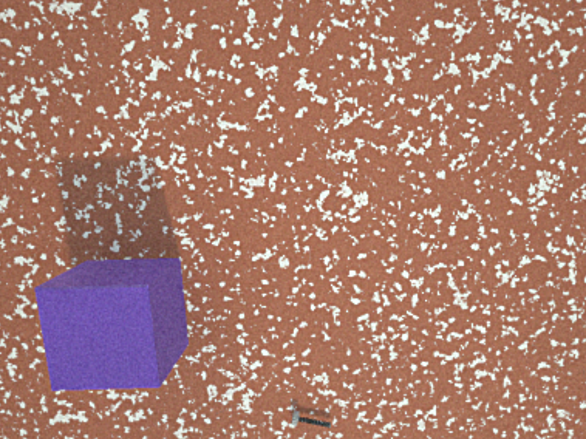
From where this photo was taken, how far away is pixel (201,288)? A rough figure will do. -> 24 centimetres
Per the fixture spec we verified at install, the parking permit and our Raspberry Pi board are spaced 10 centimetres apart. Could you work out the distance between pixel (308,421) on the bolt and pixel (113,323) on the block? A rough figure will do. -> 11 centimetres
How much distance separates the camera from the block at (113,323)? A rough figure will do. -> 20 centimetres
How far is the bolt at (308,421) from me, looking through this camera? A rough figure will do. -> 24 centimetres
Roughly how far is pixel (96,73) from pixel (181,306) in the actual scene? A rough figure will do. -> 11 centimetres
